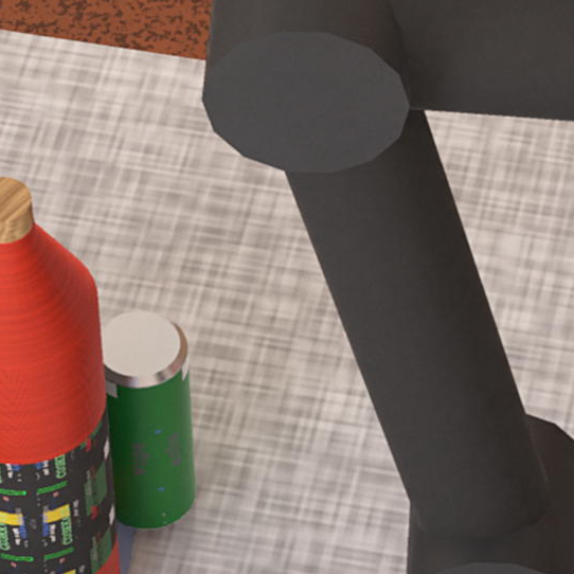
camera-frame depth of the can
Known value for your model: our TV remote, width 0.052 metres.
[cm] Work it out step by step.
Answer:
Physical size ~ 4.5 cm
Edges: (109, 423), (190, 416)
Size in pixels = sqrt((190 - 109)**2 + (423 - 416)**2) = 81 px
Focal length ~ 3990 px
Distance = focal length * physical size / size in pixels = 3990 * 4.5 / 81 = 221.7 cm
